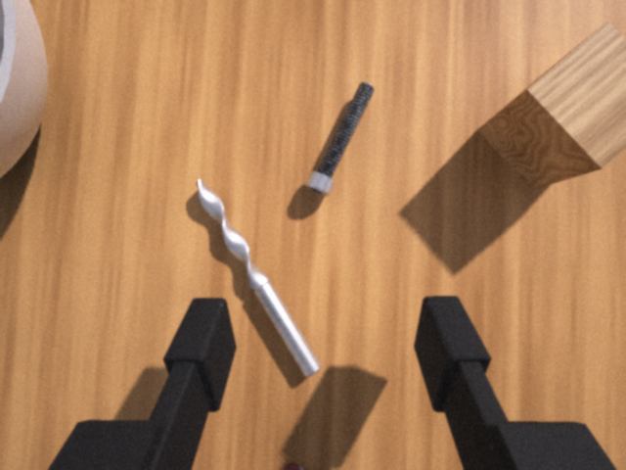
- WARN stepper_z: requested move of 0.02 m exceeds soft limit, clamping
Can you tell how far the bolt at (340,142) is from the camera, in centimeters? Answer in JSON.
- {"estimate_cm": 10.9}
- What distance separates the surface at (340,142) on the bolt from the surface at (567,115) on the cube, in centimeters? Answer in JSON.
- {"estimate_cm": 6.2}
